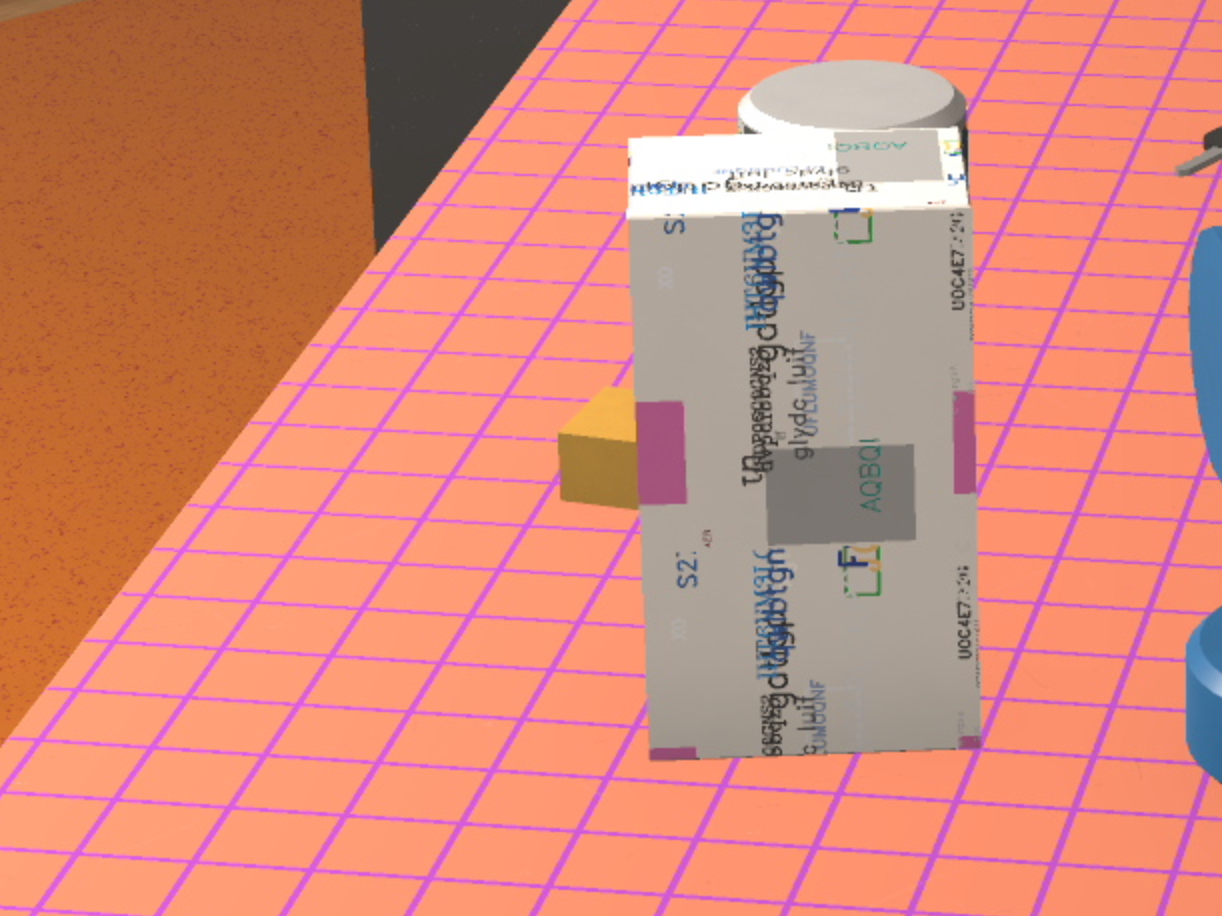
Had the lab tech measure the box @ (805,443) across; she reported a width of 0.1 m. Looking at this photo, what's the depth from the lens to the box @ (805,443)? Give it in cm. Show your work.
Real size = 10.0 cm (your figure)
Edge pixels: (637, 449), (975, 438)
Apparent size = √((975 − 637)² + (449 − 438)²) = 338 px
Focal length ≈ 5930 px
Distance = focal length × real size ÷ apparent size = 5930 × 10.0 ÷ 338 = 175.4 cm
